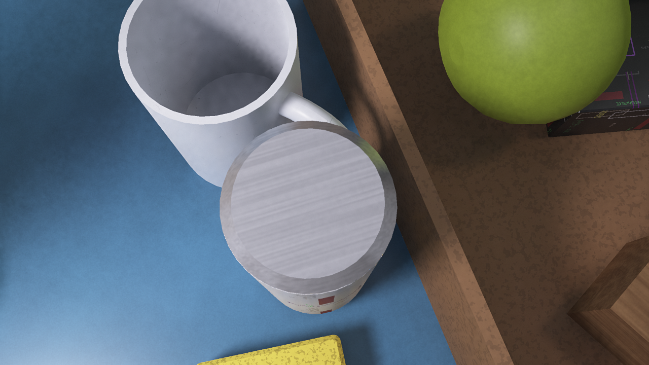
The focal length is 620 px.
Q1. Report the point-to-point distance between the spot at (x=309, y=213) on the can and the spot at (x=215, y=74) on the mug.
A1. 16.9 cm

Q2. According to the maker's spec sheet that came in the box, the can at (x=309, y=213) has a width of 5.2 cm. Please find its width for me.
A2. 5.2 cm

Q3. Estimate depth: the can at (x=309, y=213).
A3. 17.9 cm

